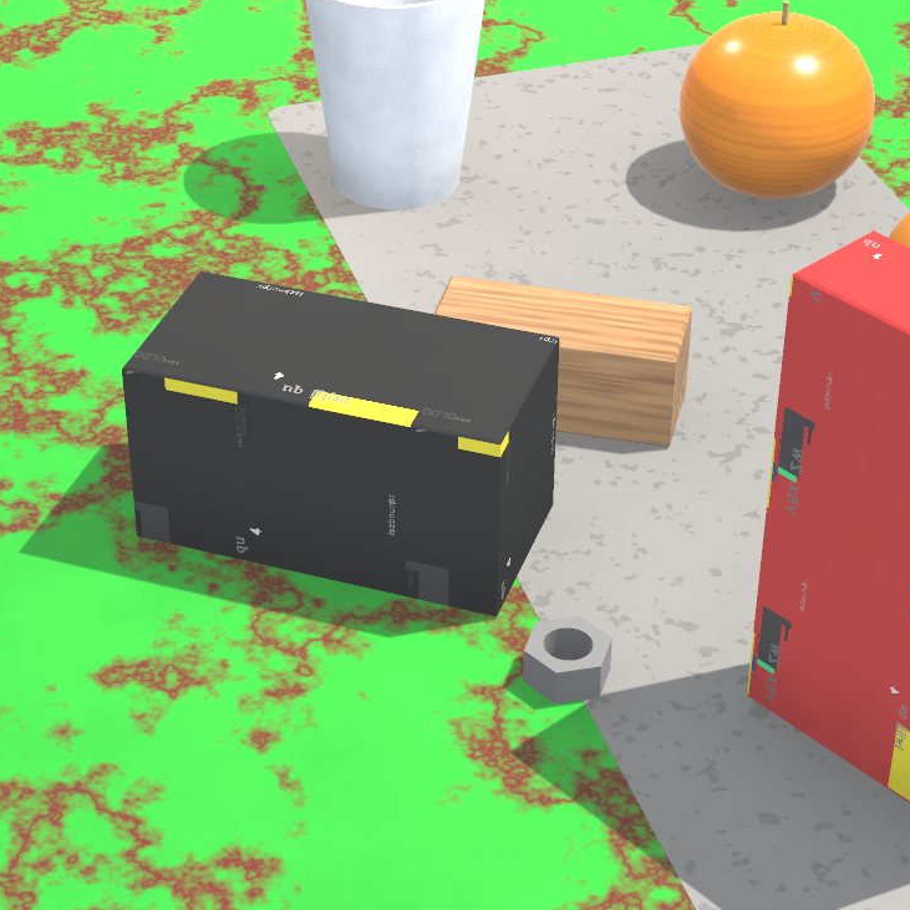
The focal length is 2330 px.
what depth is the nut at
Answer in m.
~0.767m.
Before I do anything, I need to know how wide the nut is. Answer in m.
~0.028m.
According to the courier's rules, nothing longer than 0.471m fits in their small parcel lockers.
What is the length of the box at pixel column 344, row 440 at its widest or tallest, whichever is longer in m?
~0.153m.
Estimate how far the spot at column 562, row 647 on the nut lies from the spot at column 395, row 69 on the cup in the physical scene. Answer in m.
~0.301m.
